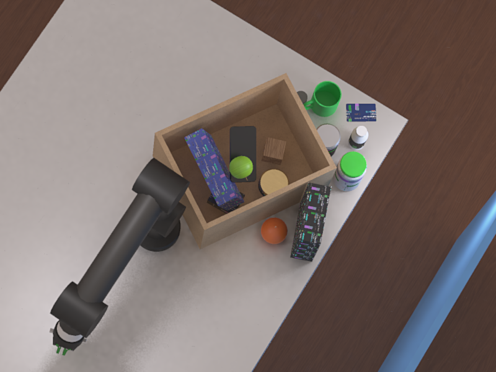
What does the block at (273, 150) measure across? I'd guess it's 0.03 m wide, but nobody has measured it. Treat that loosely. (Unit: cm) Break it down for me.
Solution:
Depth ≈ 500.6 cm
Edge pixels: (264, 149), (283, 153)
Size in the image = √((283 - 264)² + (153 - 149)²) = 19 px
Focal length ≈ 1790 px
Real size = depth × size in the image / focal length = 500.6 × 19 / 1790 = 5.3 cm
